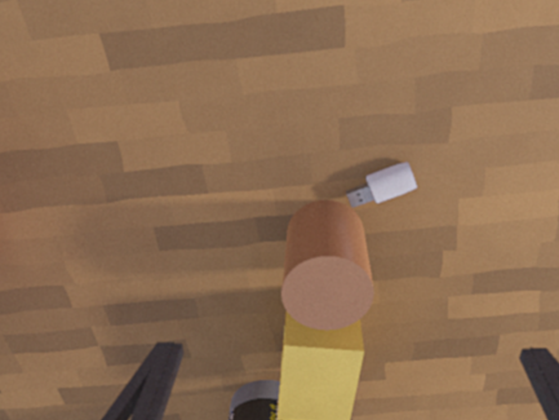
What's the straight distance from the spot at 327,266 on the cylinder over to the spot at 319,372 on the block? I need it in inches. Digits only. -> 3
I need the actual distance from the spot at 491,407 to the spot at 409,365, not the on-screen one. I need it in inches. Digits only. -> 3
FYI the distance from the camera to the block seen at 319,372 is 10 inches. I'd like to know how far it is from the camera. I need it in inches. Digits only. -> 10
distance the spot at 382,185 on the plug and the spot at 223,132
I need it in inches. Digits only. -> 3
